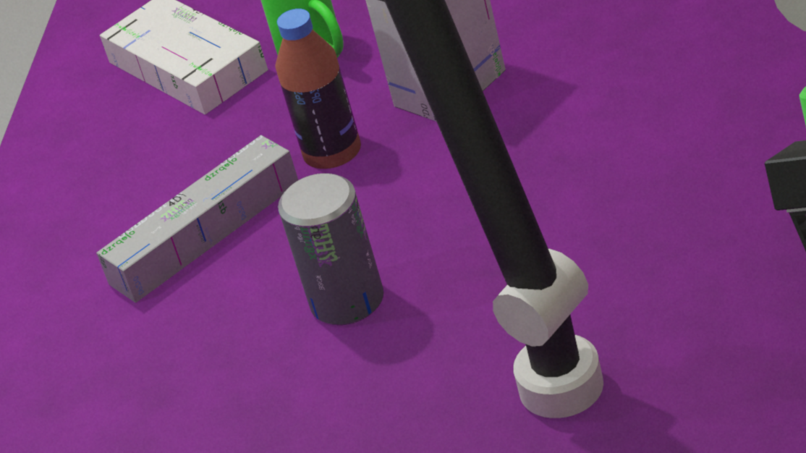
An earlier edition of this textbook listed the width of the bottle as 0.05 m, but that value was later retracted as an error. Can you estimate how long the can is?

Maybe 0.13 m.

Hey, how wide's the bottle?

I'd say 0.06 m.

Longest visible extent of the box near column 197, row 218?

It's 0.2 m long.

